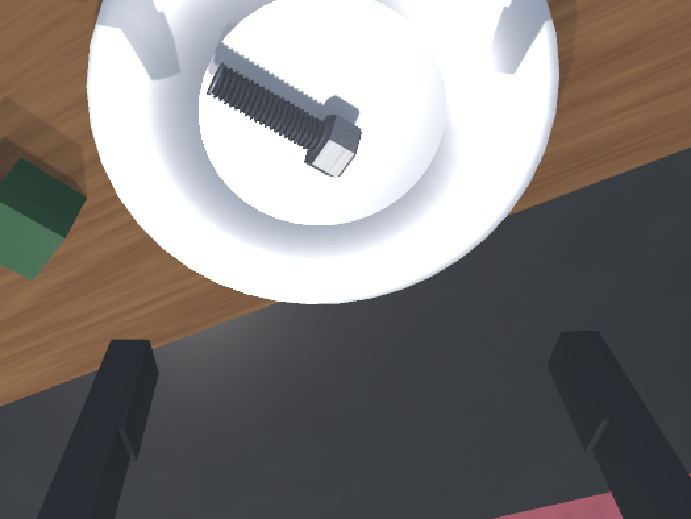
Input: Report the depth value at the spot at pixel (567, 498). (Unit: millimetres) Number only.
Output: 400
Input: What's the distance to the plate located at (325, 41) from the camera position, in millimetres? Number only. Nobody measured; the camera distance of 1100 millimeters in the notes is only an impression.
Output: 181
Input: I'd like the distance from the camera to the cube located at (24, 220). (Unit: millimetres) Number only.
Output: 188
